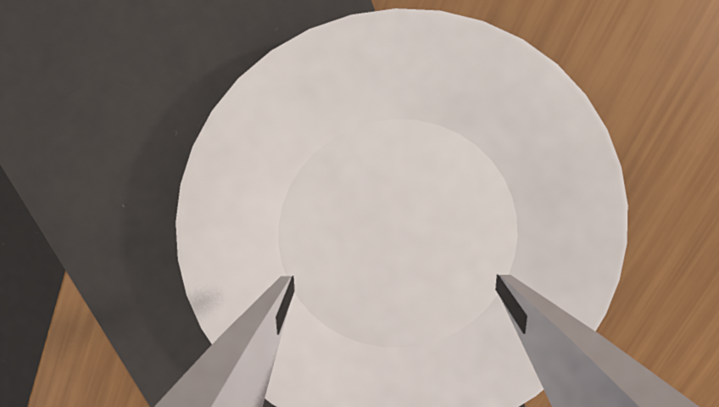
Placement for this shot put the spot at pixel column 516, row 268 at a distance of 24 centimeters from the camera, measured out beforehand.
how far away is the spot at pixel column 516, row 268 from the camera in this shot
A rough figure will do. 24 centimeters.
